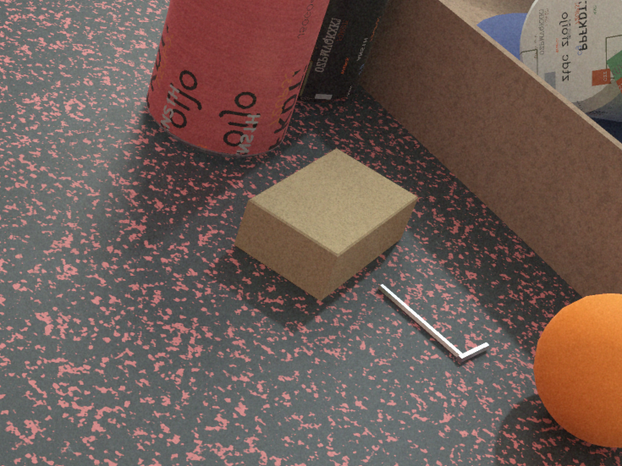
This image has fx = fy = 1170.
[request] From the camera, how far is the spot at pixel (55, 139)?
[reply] Its depth is about 55.1 centimeters.
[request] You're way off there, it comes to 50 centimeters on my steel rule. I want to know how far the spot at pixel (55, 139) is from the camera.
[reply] 50 centimeters.
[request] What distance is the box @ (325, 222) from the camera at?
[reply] 46.5 centimeters from the camera.
